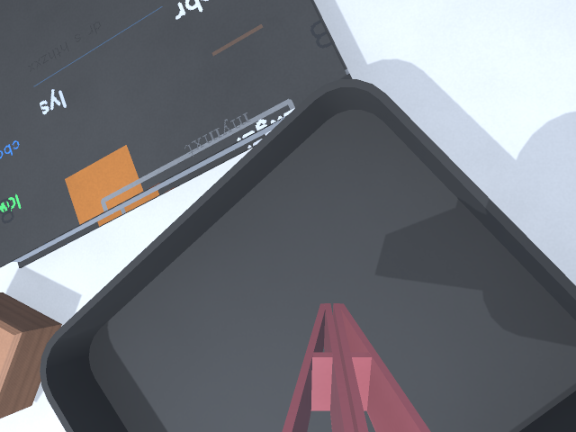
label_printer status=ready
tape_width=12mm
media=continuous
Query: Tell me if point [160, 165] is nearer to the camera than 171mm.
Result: yes
